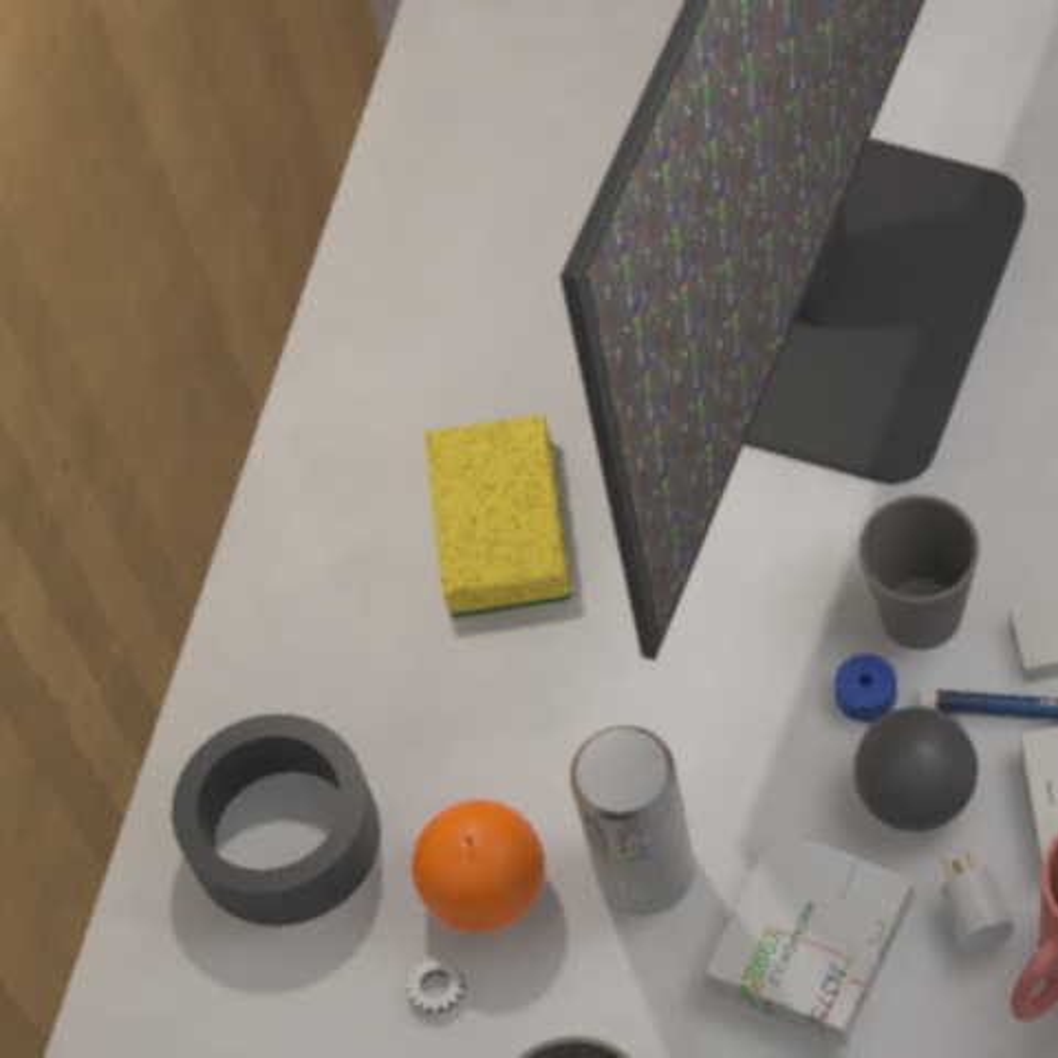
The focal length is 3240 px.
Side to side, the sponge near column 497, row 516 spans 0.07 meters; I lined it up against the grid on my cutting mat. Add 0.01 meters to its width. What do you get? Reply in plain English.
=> That would be 0.08 meters.
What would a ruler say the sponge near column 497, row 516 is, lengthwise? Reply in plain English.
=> It's 0.11 meters long.
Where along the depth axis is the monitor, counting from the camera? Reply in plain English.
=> The depth is 1.66 meters.
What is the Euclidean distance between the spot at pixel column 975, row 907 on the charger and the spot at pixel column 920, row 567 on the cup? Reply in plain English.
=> 0.22 meters
